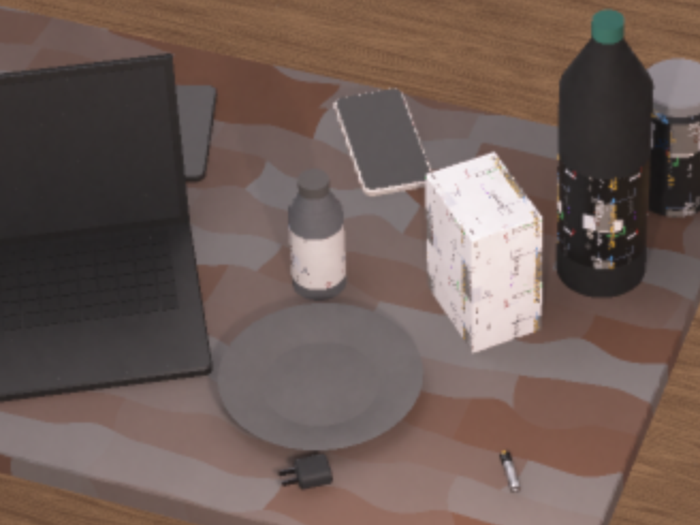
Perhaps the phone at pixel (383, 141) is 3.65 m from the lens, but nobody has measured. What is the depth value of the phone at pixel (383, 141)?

3.1 m.

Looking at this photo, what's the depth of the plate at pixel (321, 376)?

2.86 m.

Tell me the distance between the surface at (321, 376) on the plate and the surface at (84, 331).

0.24 m.

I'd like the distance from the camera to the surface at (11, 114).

2.92 m.

